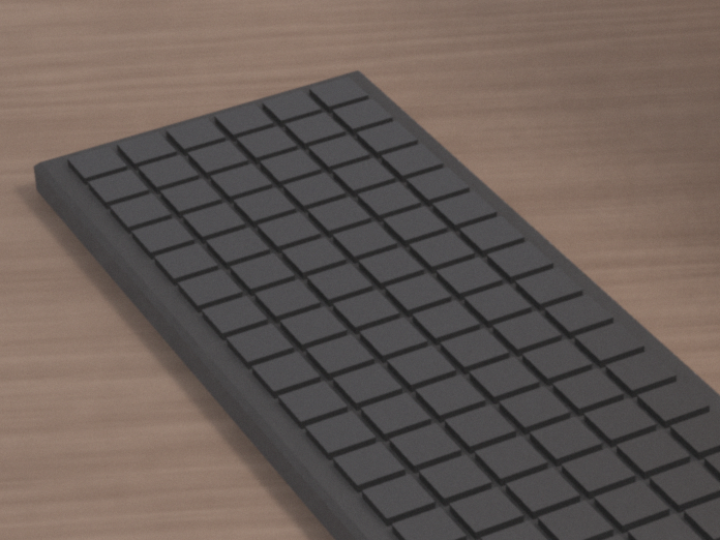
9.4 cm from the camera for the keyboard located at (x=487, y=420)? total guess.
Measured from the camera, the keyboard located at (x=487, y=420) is 92.5 cm away.
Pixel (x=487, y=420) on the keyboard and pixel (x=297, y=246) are 12.1 cm apart.
